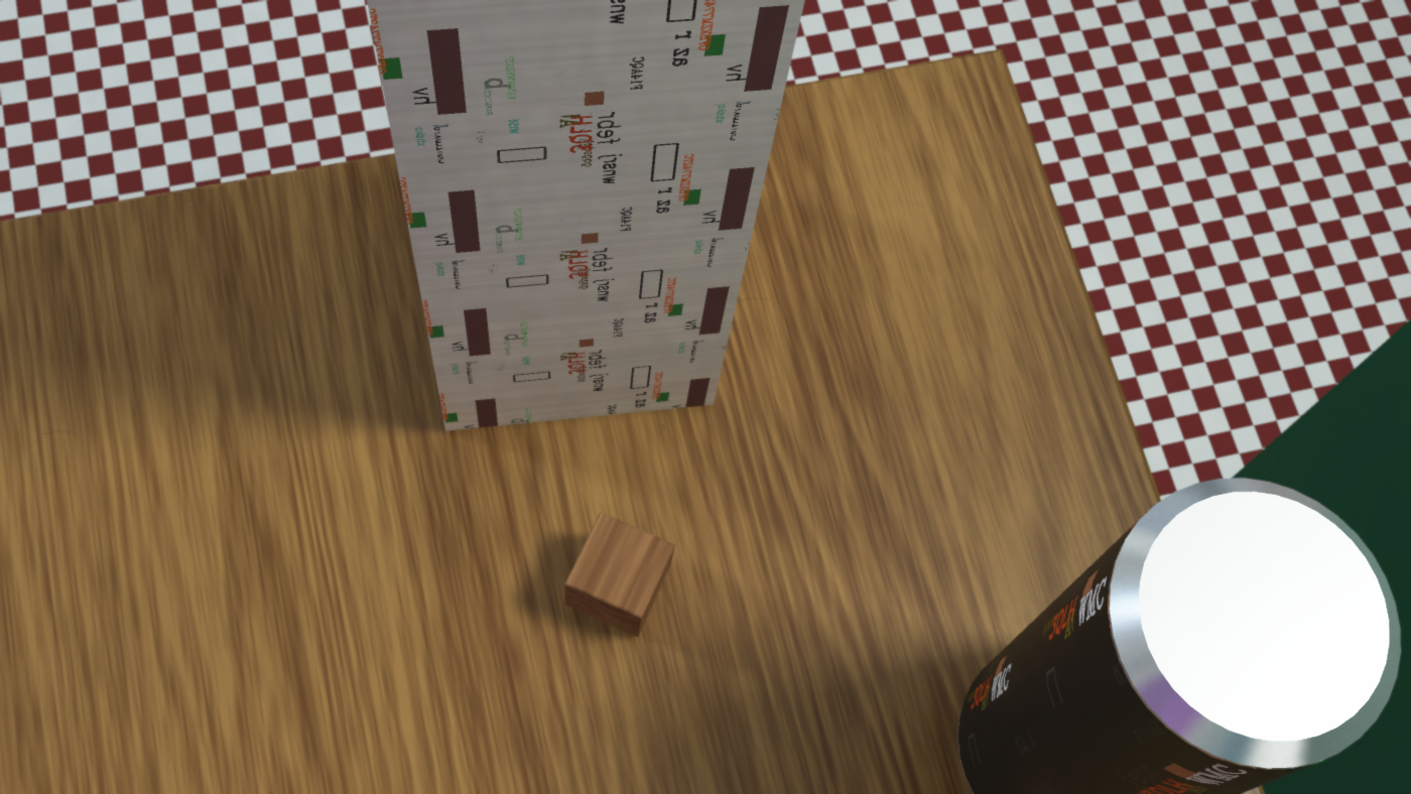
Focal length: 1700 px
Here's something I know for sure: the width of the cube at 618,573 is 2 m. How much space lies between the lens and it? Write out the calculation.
2 m can't be right, so I'll go by the picture.
Real size: about 2.1 cm
Edges: (578, 556), (658, 592)
Size in the image = sqrt((658 - 578)^2 + (592 - 556)^2) = 88 px
Depth = focal length * real size / size in the image = 1700 * 2.1 / 88 = 40.6 cm
